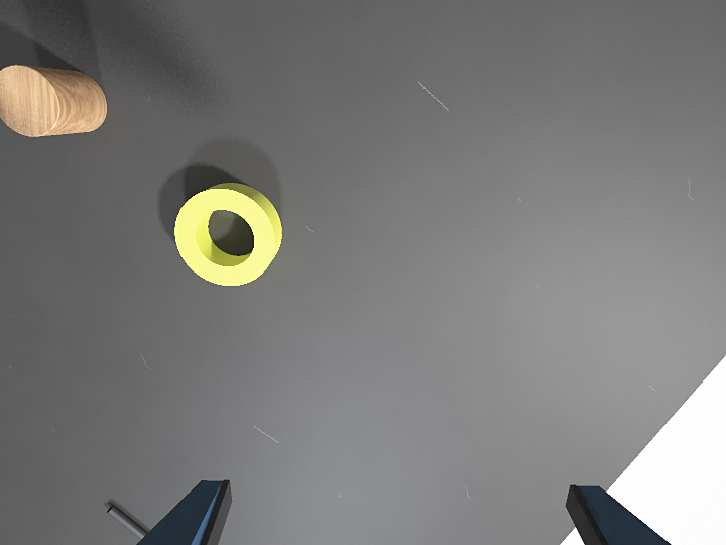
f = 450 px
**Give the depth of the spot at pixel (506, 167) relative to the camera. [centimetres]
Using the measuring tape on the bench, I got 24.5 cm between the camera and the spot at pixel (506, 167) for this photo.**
You said it's 24.5 cm.

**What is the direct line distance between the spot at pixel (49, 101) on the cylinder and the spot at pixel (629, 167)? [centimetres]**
Straight line: 28.7 cm.

